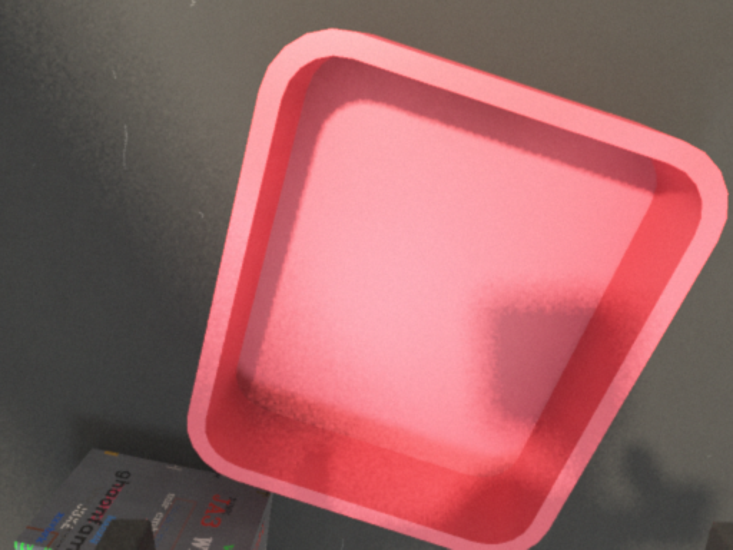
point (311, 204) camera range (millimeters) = 234
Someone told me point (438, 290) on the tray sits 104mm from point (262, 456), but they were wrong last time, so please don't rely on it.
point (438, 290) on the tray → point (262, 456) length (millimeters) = 102
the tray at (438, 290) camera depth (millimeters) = 242
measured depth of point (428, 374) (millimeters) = 257
